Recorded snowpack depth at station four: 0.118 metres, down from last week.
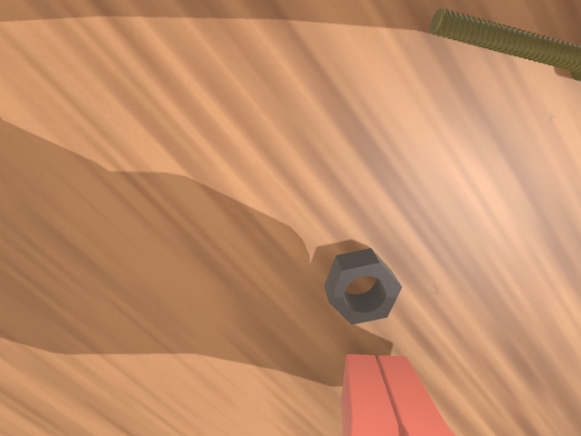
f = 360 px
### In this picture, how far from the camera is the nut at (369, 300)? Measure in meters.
About 0.096 metres.

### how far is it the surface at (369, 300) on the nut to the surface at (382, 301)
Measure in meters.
About 0.005 metres.

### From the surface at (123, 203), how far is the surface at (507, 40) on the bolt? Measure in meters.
About 0.091 metres.

